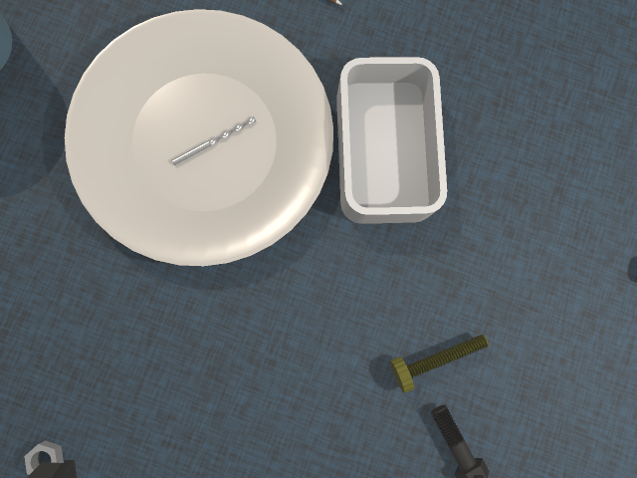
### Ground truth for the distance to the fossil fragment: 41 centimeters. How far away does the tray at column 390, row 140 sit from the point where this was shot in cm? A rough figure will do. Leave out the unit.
33

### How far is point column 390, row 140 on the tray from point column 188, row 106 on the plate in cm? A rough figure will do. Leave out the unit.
12

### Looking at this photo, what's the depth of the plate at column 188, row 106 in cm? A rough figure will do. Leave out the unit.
32

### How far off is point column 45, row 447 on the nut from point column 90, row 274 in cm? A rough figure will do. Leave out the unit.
10

